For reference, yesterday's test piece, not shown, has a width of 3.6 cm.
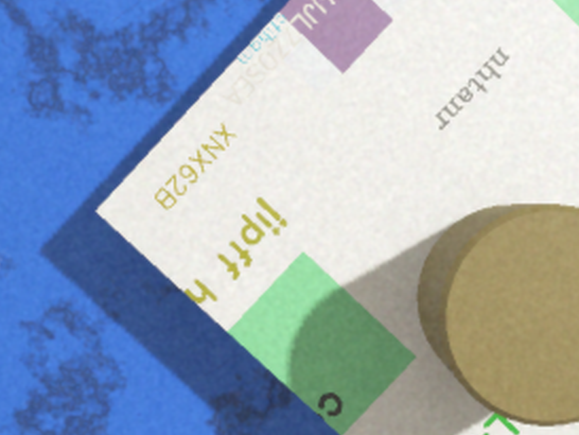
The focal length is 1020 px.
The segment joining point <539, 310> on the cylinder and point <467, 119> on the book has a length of 6.4 cm.
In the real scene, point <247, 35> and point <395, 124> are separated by 5.5 cm, point to point.
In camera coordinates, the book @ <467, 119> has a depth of 25.7 cm.
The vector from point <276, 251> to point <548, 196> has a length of 7 cm.
